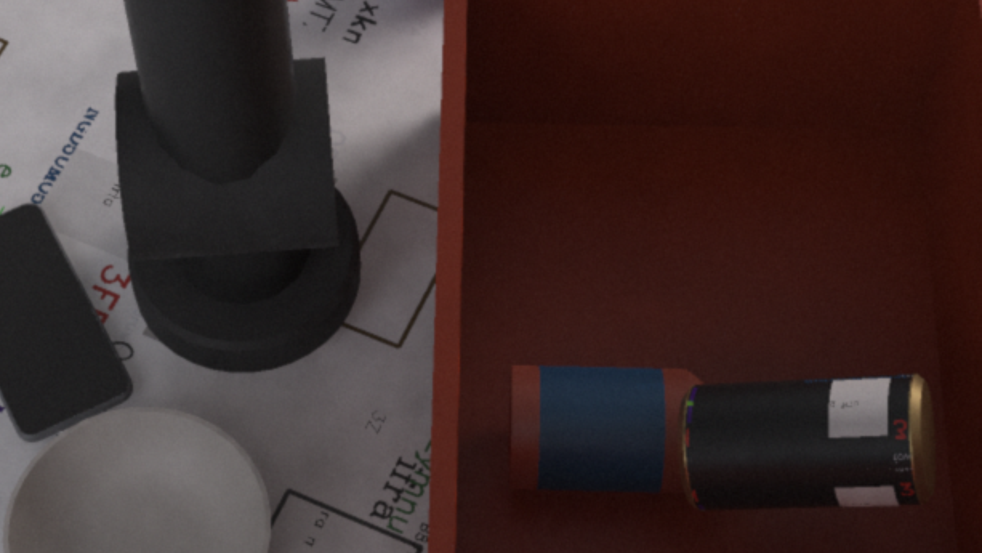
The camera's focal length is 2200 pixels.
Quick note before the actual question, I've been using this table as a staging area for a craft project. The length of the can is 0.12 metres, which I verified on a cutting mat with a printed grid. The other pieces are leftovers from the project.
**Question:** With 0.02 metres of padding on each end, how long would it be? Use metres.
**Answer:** It works out to 0.16 metres.

